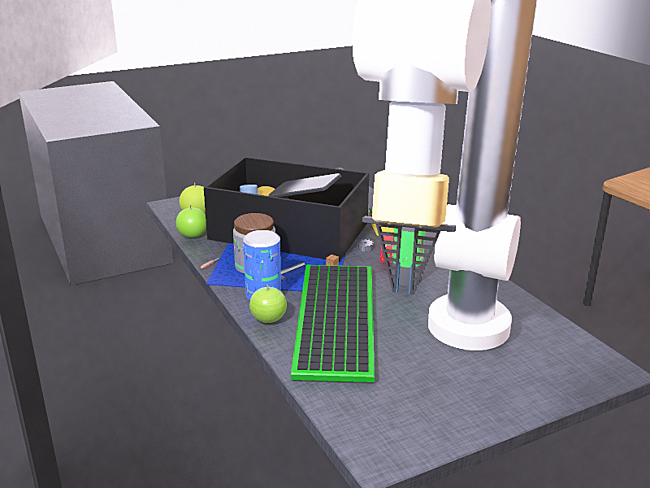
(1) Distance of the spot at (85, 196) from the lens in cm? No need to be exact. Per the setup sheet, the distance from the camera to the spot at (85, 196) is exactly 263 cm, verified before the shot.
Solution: 263
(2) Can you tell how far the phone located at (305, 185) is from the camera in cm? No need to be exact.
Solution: 157
